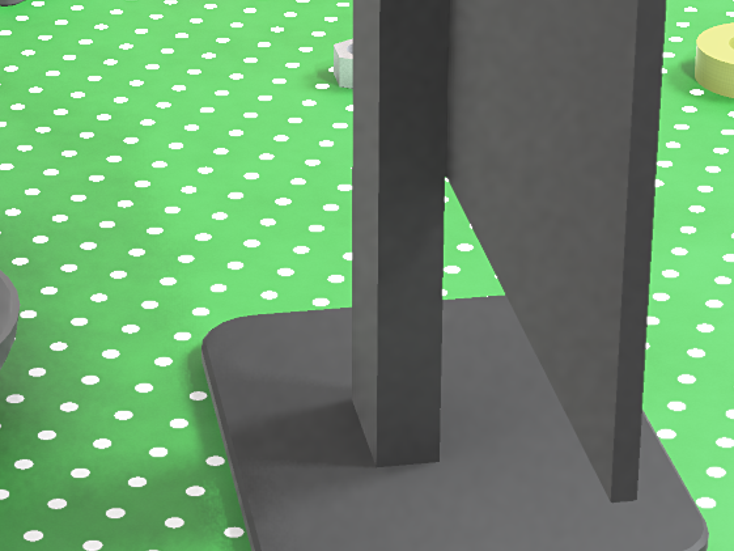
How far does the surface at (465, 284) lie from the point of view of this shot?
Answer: approximately 117.4 centimeters
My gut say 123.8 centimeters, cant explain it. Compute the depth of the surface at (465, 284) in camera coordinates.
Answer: approximately 117.4 centimeters
